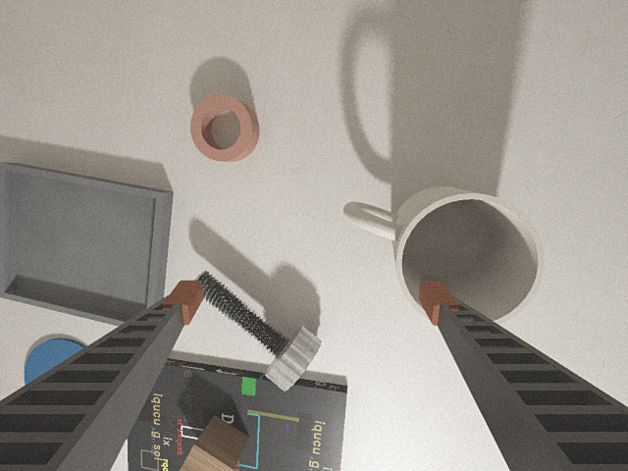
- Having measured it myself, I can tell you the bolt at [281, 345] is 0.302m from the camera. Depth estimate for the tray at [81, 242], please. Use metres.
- The tray at [81, 242] has a depth from the camera of 0.347m.
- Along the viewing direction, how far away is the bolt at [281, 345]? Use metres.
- The bolt at [281, 345] is at a depth of 0.302m.
